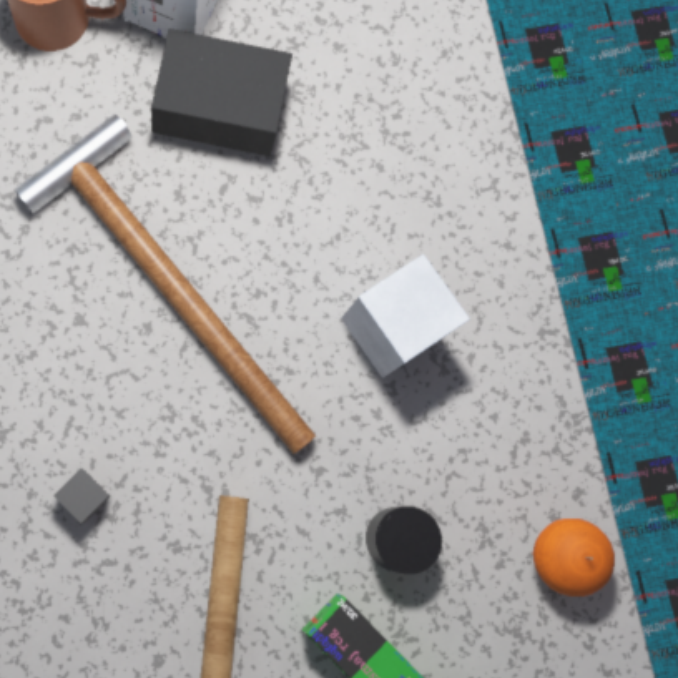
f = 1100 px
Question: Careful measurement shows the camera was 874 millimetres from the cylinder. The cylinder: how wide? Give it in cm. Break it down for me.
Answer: Distance = 87.4 cm, as given
Endpoints: (366, 540), (441, 540)
Size in the image = 441 - 366 = 75 px
Physical size = distance · size in the image / focal length = 87.4 · 75 / 1100 = 6.0 cm
